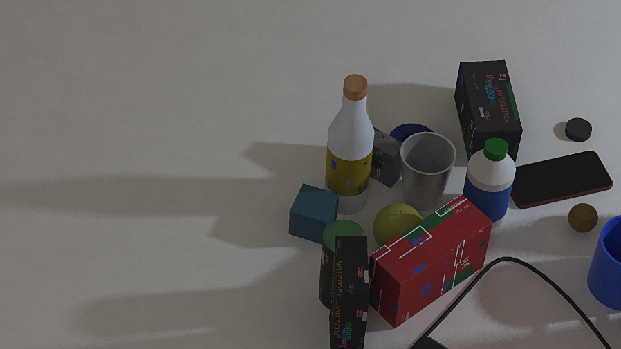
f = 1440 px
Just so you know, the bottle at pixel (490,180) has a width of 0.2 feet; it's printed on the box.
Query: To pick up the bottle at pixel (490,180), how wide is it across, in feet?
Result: 0.2 feet
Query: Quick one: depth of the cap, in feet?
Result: Around 6.7 feet
